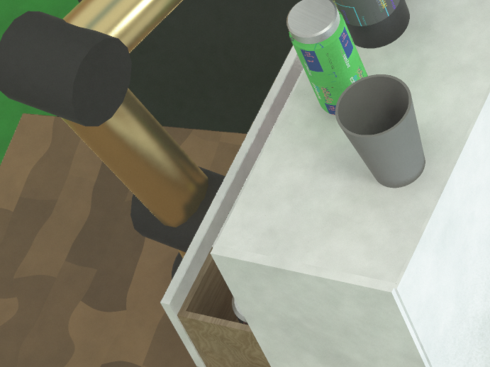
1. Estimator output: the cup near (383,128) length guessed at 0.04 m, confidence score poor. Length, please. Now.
The longest visible dimension of the cup near (383,128) is 0.12 m.
